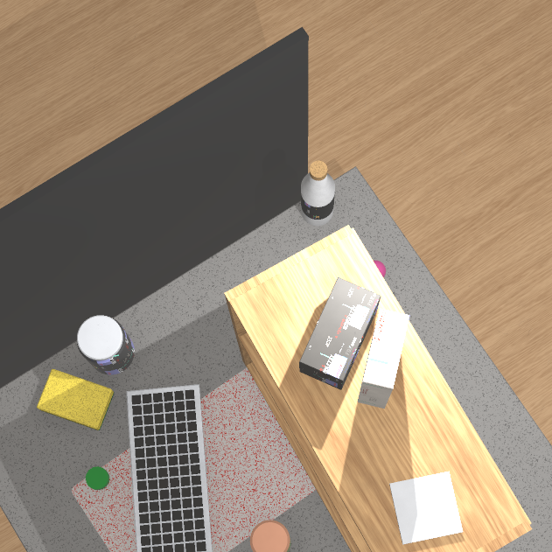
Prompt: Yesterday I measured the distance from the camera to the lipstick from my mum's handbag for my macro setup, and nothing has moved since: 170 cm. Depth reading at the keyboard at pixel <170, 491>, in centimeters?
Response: 215 cm

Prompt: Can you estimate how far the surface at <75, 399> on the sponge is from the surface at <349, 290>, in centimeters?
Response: 73 cm

